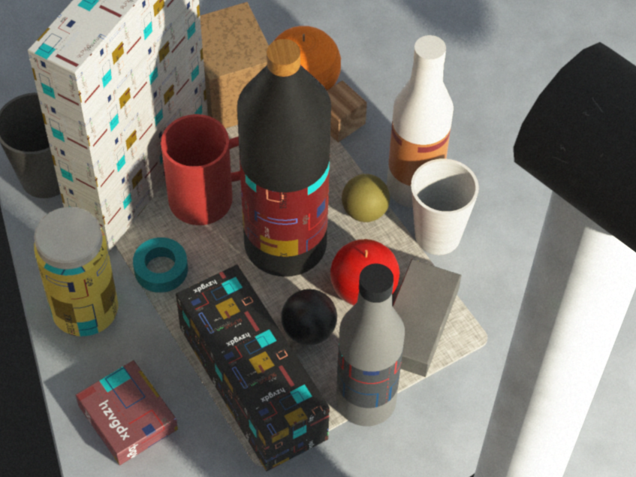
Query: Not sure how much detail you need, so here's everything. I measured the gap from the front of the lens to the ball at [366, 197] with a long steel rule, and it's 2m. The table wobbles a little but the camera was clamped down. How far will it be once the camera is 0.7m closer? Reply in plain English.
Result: That would be 1.3m.
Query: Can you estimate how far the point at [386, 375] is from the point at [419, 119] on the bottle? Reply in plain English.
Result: Straight line: 0.34m.
